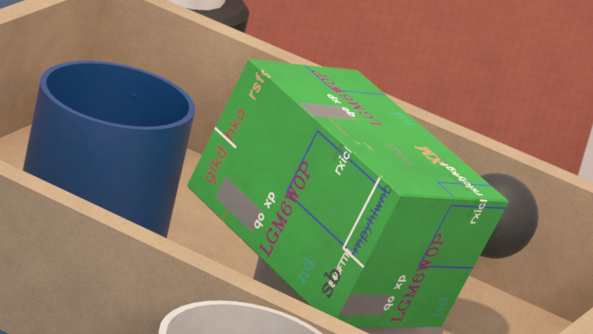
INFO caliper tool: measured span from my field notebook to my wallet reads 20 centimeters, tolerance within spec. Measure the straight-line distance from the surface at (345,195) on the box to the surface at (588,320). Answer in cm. 13
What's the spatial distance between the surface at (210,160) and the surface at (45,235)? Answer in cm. 9
